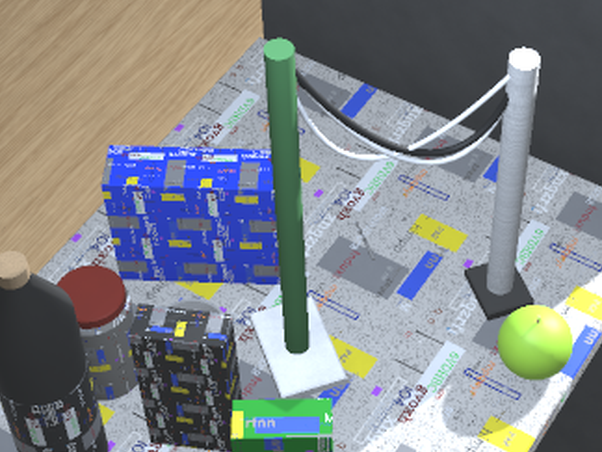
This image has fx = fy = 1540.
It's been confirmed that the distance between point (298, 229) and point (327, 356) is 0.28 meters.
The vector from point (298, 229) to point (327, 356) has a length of 0.28 meters.
